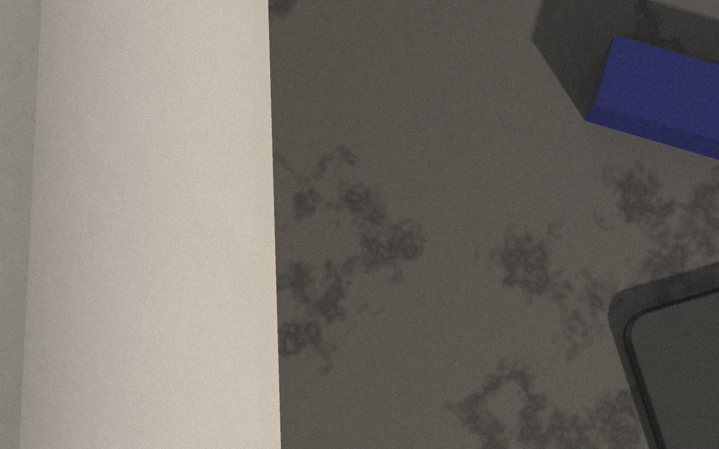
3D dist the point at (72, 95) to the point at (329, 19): 304 millimeters.
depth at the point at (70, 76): 328 millimeters.
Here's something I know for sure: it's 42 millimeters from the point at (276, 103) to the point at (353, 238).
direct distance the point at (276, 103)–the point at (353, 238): 42 millimeters.
